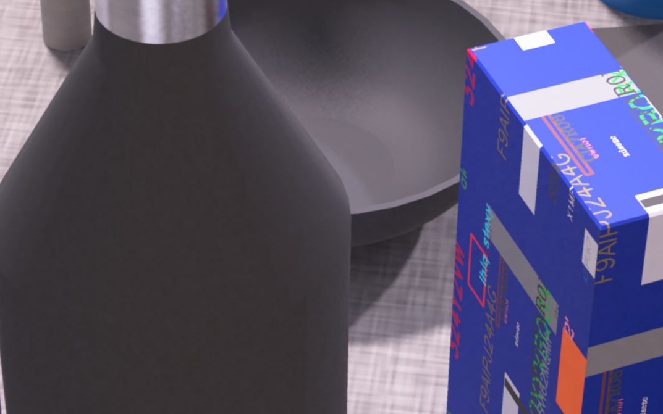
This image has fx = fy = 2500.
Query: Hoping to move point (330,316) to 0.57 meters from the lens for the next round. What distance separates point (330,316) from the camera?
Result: 0.6 meters.
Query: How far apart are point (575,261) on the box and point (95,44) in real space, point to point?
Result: 0.204 meters.
